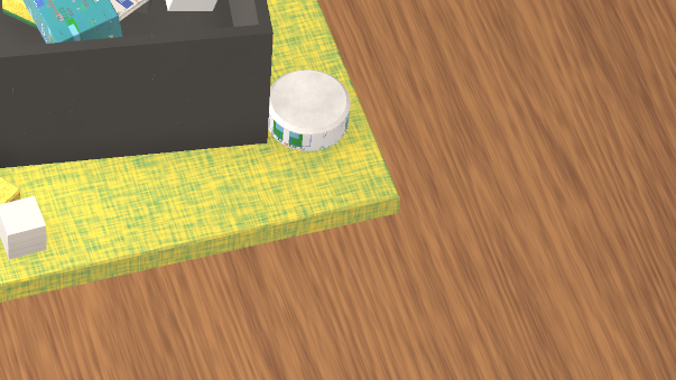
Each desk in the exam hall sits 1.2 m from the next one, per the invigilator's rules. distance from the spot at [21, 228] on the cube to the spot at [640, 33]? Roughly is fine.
1.7 m.
